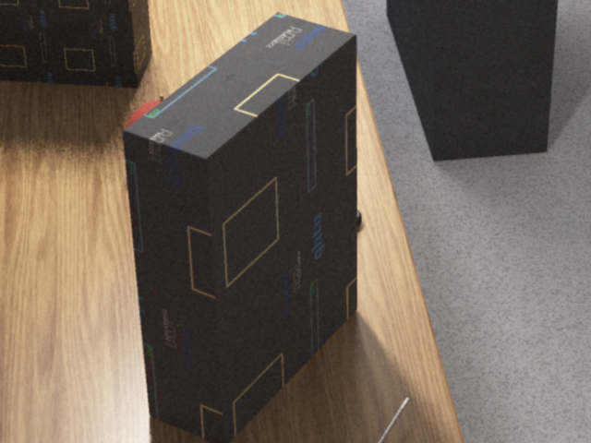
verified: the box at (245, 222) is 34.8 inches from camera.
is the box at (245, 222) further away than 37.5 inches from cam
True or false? False
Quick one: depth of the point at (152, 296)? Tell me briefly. It's 35.7 inches away.
